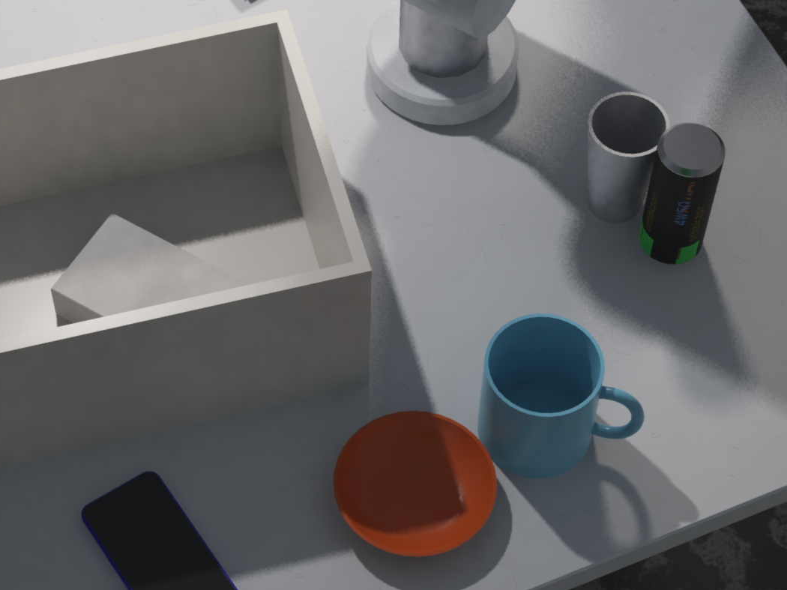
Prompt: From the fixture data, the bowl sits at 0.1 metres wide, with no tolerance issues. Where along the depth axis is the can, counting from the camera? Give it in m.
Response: 1.34

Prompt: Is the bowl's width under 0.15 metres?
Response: Yes.

